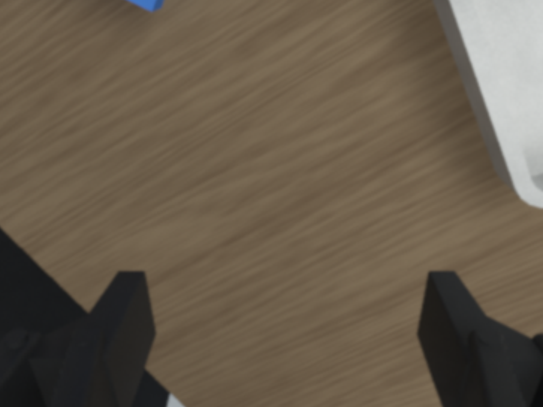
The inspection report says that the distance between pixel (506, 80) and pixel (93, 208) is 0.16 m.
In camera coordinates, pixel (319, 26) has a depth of 0.157 m.
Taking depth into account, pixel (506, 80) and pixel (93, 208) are 0.16 m apart.
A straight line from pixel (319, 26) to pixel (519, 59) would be 0.068 m long.
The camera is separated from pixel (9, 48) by 0.161 m.
